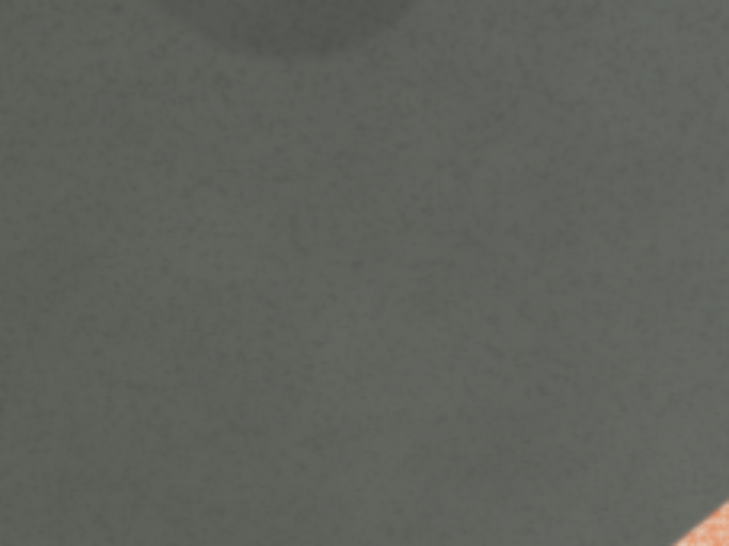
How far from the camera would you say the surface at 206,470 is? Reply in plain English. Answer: Around 0.535 m.
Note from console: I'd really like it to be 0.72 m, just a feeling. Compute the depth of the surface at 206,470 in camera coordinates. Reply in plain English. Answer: The camera is 0.535 m from the surface at 206,470.
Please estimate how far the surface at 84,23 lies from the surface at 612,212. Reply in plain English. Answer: ~0.174 m
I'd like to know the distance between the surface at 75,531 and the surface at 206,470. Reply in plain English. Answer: Somewhere around 0.059 m.
